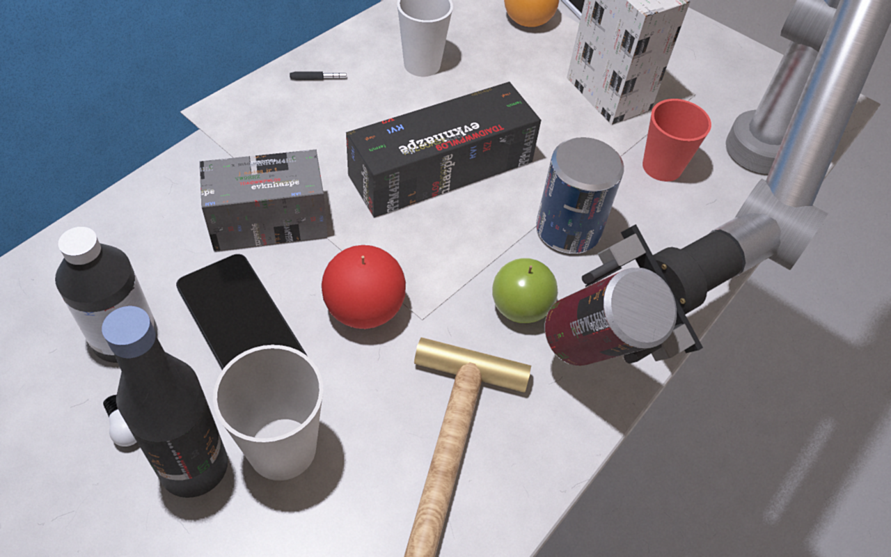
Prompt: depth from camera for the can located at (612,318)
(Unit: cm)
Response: 63

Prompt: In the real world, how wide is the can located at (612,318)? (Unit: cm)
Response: 6

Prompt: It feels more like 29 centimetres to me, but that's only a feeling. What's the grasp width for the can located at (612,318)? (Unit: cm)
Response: 6

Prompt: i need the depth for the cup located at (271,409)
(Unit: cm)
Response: 72

